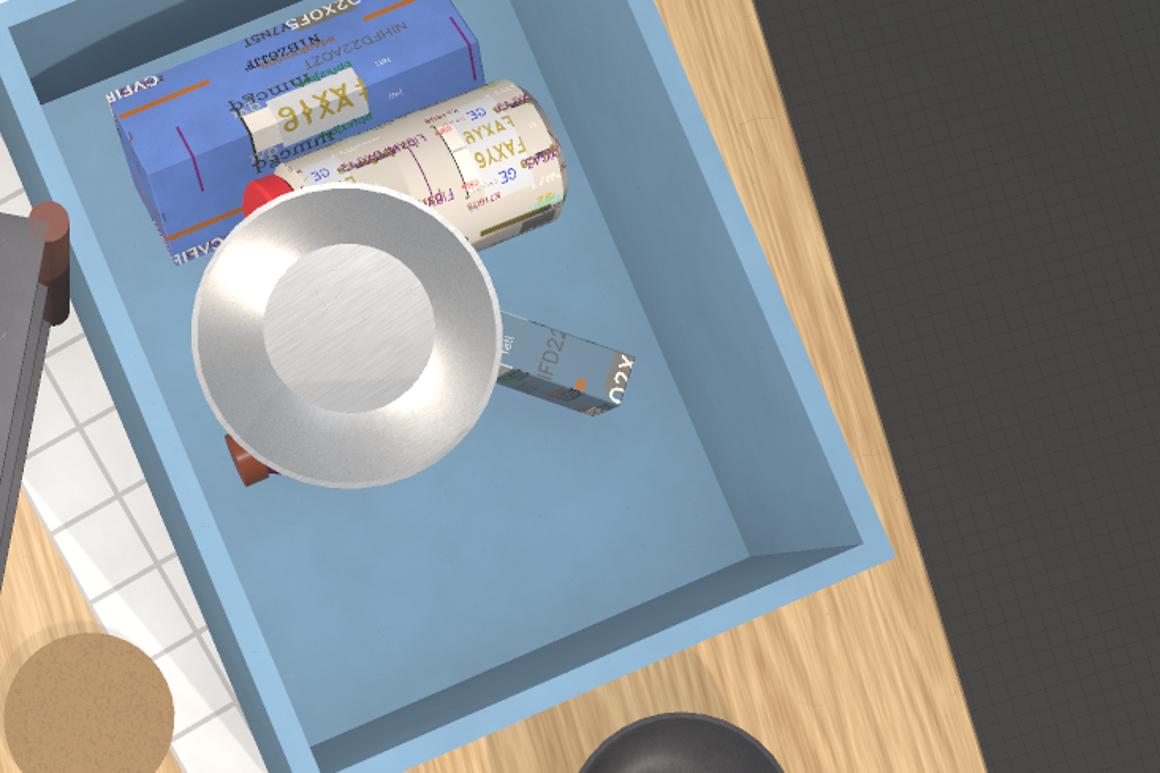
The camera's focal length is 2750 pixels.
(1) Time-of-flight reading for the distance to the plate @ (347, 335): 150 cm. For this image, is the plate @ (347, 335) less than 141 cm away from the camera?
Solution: no
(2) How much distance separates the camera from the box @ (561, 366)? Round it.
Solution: 158 cm
